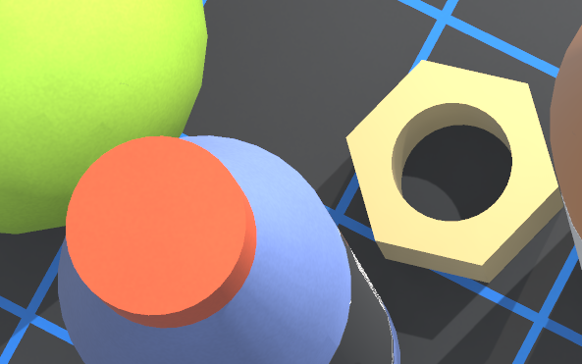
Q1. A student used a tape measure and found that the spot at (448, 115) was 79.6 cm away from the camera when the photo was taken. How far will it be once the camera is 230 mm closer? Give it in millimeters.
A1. That comes to 566 mm.

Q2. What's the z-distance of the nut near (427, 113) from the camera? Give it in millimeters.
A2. That's 789 mm.

